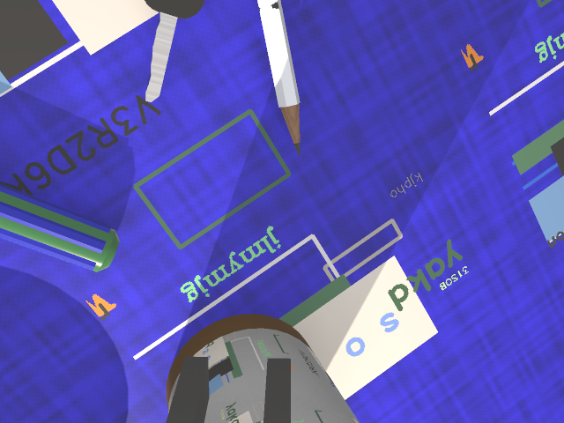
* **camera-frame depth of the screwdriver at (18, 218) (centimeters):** 20.4
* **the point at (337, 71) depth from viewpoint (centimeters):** 23.8
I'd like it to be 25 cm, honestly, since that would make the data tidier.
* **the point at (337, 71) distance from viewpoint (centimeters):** 23.8
